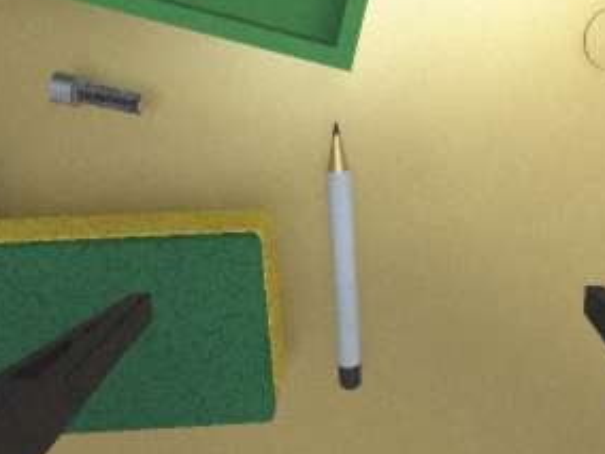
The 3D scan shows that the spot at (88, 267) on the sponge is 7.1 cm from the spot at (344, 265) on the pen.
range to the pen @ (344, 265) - 17.9 cm
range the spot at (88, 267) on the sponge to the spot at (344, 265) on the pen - 7.1 cm
